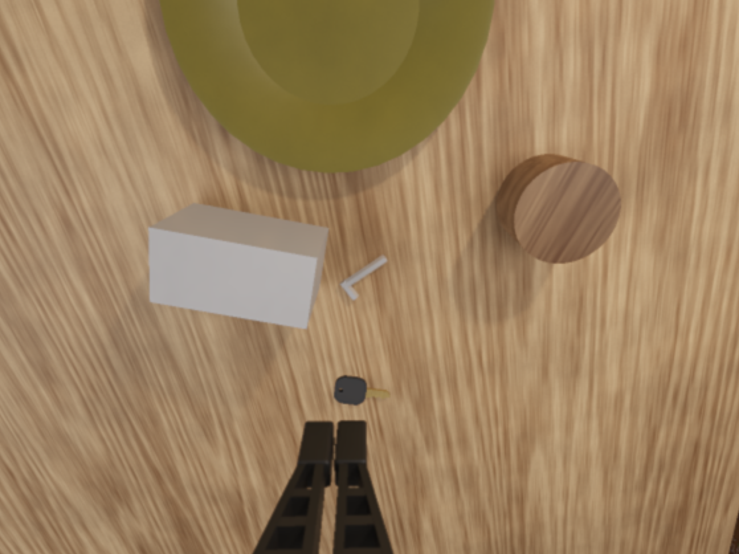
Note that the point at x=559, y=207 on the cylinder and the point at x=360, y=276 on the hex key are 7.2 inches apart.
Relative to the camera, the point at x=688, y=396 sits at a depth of 18 inches.
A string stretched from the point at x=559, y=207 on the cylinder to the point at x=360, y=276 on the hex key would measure 7.2 inches.
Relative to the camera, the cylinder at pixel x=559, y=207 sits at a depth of 12.8 inches.
